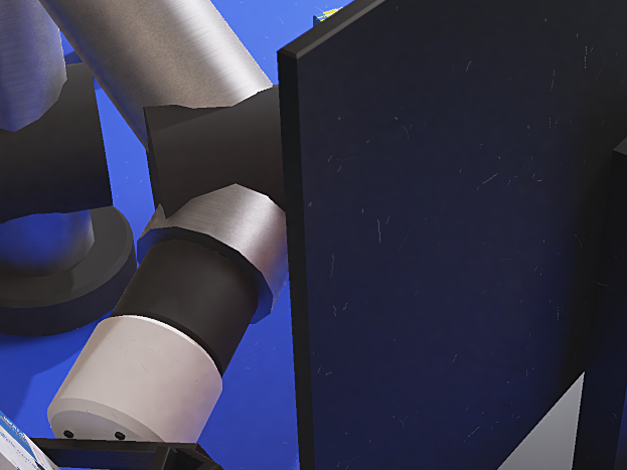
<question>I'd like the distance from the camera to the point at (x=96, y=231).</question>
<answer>39 in</answer>
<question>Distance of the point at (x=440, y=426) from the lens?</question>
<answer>23.5 in</answer>
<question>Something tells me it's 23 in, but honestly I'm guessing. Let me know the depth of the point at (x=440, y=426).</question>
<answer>23.5 in</answer>
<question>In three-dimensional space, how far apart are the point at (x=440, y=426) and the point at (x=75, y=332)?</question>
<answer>16.8 in</answer>
